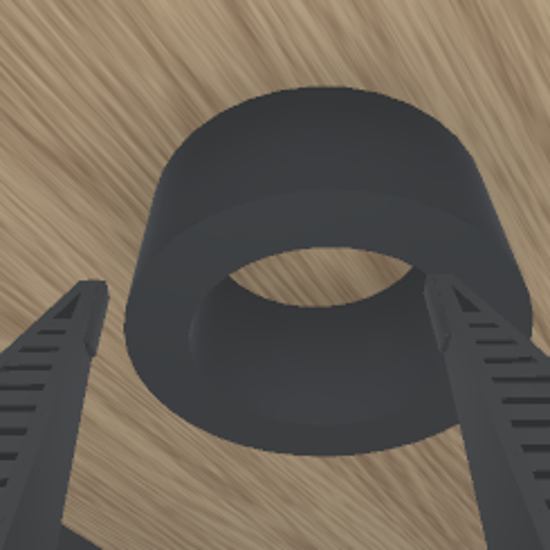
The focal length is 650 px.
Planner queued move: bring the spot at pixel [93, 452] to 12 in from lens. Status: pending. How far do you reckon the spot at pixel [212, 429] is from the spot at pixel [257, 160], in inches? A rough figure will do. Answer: Somewhere around 4 in.
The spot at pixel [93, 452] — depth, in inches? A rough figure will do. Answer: I'd say 13 in.
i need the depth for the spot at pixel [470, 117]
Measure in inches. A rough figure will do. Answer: I'd estimate 7 in.
